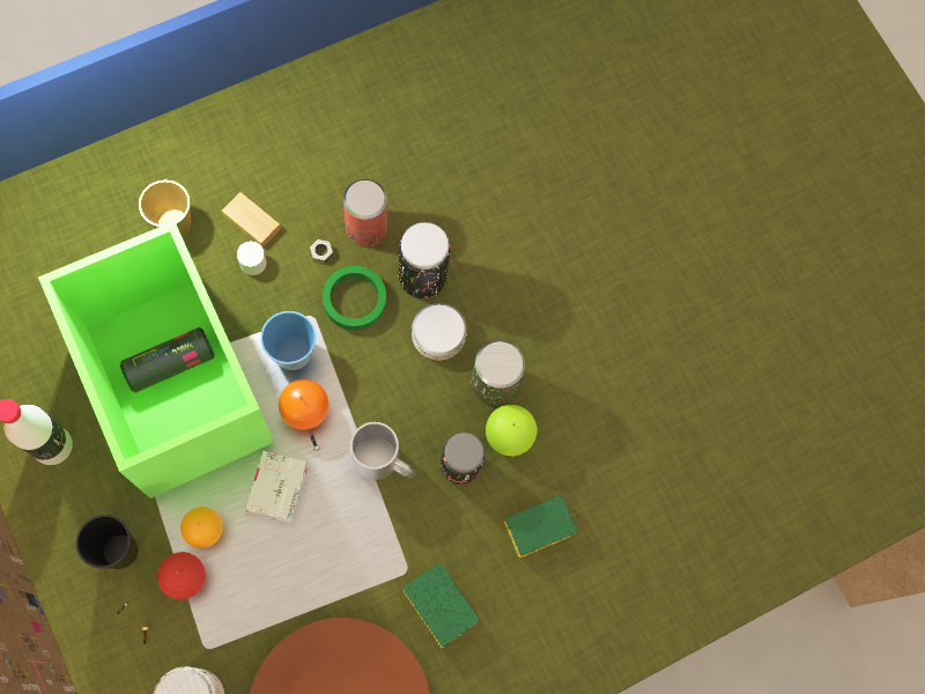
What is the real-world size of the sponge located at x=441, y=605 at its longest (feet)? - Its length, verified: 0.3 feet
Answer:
0.3 feet
